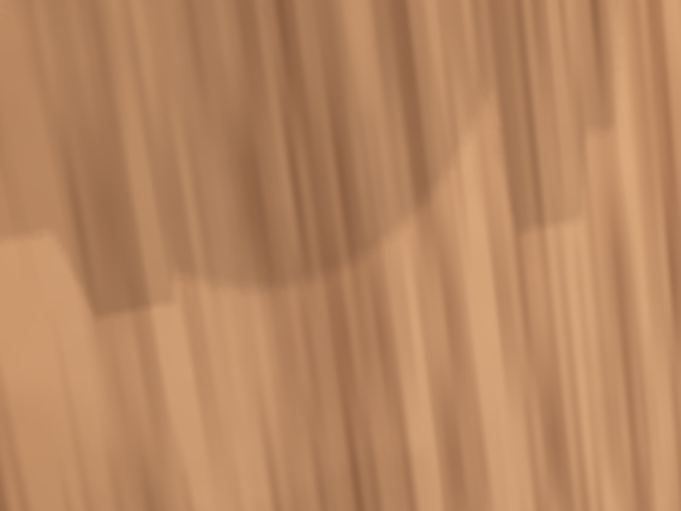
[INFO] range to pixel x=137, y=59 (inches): 5.8
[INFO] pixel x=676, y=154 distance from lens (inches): 6.8
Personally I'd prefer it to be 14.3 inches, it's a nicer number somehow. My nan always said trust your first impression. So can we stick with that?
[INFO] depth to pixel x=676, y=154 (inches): 6.8
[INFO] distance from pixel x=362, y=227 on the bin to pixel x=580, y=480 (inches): 2.9
